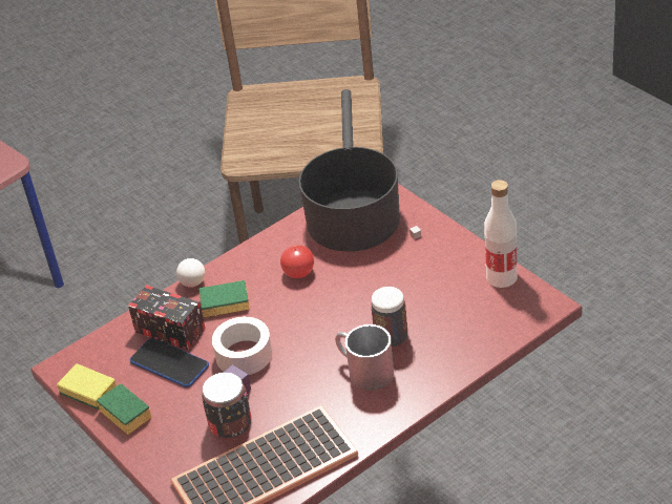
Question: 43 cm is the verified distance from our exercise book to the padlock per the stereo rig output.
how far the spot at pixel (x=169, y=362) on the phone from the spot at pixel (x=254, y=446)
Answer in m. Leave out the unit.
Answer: 0.29

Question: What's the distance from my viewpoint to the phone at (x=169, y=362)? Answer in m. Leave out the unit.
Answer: 2.63

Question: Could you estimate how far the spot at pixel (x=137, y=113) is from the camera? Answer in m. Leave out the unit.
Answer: 4.79

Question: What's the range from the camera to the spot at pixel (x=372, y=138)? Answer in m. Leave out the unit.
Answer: 3.8

